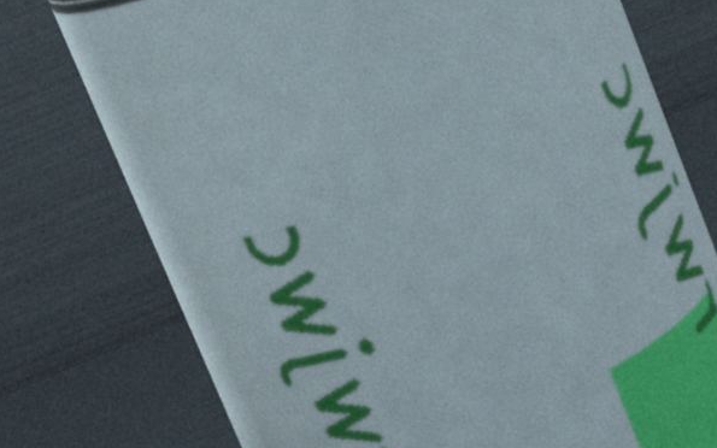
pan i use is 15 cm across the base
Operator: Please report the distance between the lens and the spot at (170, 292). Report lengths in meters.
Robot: 0.688
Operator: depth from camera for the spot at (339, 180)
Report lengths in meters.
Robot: 0.338
